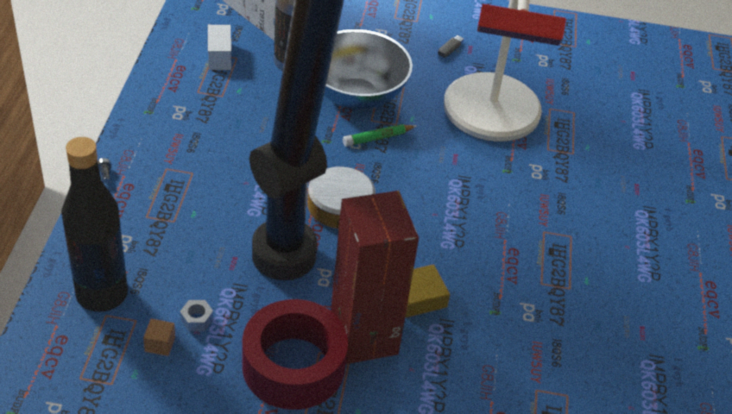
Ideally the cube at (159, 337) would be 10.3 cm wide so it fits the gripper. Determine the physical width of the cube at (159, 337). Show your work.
Depth: about 119.0 cm
Opposite edges: (145, 334), (173, 339)
Span in the image = sqrt((173 - 145)^2 + (339 - 334)^2) = 28 px
Focal length: about 1080 px
Actual span = depth * span in the image / focal length = 119.0 * 28 / 1080 = 3.1 cm
